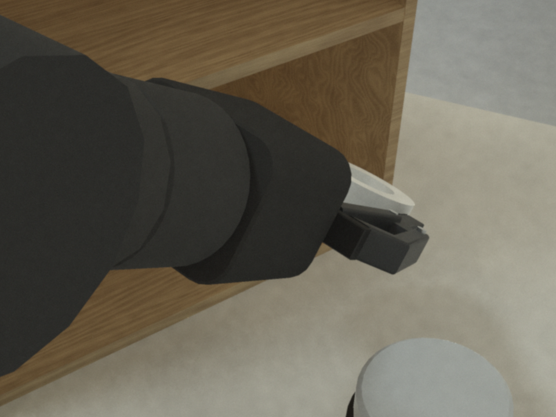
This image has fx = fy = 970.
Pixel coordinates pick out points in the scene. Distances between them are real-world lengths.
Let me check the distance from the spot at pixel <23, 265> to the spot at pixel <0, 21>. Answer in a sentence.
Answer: I'd say 5.3 cm.
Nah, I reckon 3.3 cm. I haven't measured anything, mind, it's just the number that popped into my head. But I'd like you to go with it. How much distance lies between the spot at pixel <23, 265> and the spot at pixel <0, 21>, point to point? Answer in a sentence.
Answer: It comes to 5.3 cm.
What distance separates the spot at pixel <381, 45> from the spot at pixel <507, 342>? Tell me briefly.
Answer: ~18.5 cm
